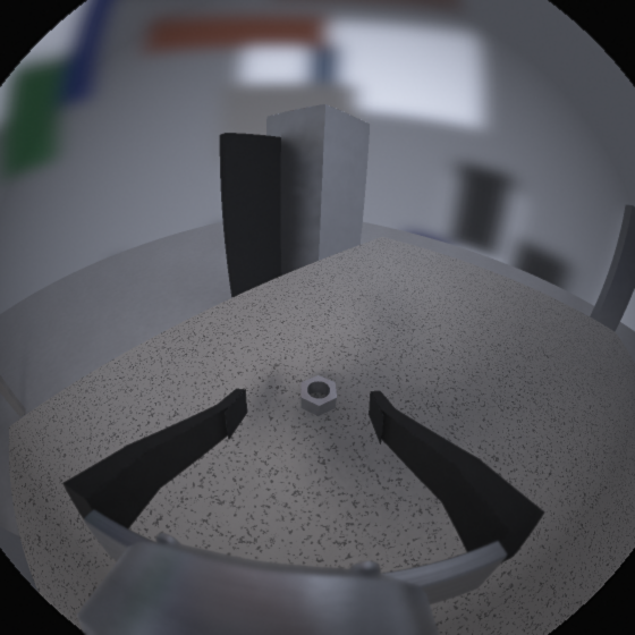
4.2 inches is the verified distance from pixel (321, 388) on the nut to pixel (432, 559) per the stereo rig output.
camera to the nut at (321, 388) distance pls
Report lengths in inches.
5.2

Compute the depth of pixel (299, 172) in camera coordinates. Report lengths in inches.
37.2

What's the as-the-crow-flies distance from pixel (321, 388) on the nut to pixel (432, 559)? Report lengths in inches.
4.2

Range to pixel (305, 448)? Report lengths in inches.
4.1

